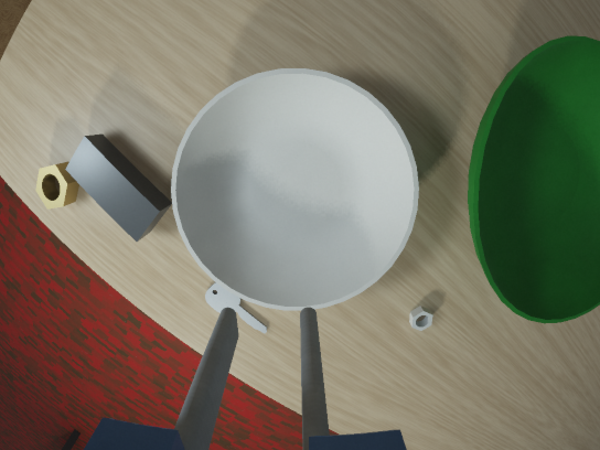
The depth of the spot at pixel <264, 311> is 0.246 metres.
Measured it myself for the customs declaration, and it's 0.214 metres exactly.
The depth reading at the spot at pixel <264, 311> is 0.214 metres.
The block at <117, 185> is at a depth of 0.171 metres.
